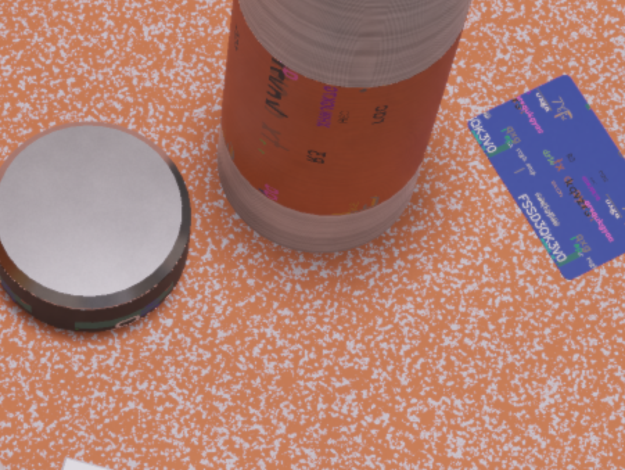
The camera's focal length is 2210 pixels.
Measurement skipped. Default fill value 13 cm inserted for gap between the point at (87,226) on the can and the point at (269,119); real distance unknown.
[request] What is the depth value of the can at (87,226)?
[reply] 90.4 cm.
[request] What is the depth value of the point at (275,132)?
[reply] 85.6 cm.
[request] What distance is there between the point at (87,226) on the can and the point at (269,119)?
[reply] 10.1 cm.
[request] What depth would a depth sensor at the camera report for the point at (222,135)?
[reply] 92.3 cm.
